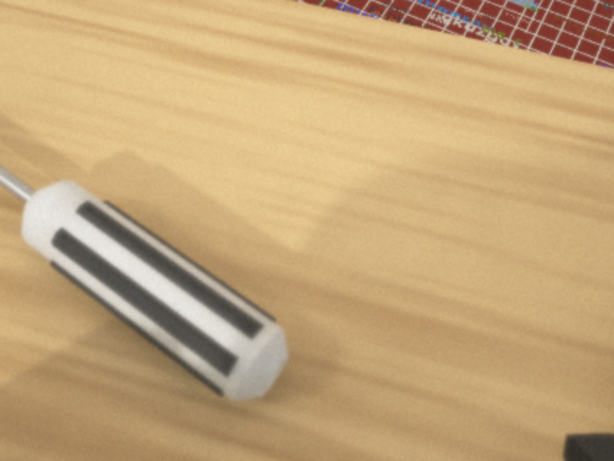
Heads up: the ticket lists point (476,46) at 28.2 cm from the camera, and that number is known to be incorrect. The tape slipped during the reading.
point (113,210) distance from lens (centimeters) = 10.6
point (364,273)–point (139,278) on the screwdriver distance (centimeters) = 4.2
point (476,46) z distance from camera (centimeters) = 14.6
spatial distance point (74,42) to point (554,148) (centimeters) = 10.6
